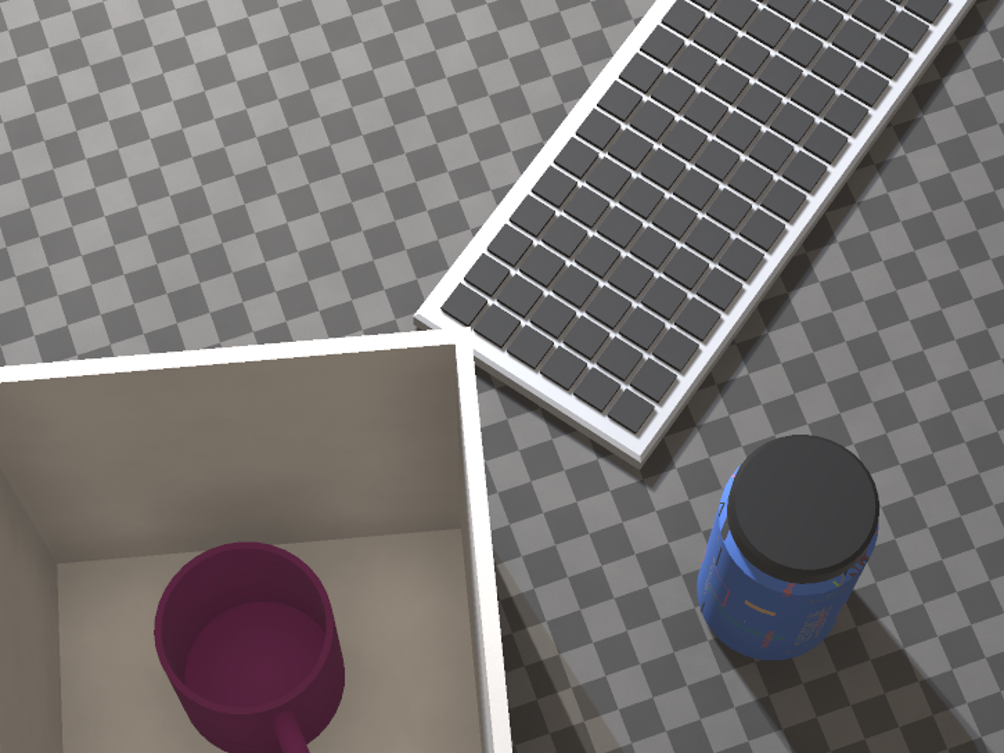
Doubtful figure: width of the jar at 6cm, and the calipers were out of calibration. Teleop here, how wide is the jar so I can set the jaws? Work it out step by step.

Depth ≈ 92.9 cm
Endpoints: (718, 513), (857, 582)
Size in pixels = √((857 − 718)² + (582 − 513)²) = 155 px
Focal length ≈ 2260 px
Real size = depth × size in pixels / focal length = 92.9 × 155 / 2260 = 6.4 cm
